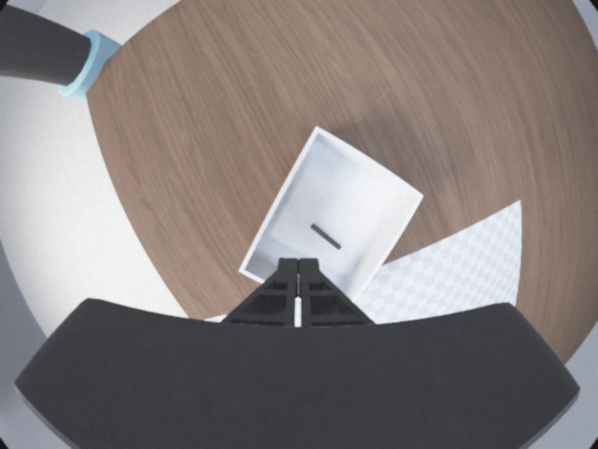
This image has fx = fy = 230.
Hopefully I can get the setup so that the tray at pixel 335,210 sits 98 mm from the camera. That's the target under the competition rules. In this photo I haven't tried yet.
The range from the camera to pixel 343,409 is 21 mm.
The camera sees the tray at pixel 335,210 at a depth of 182 mm.
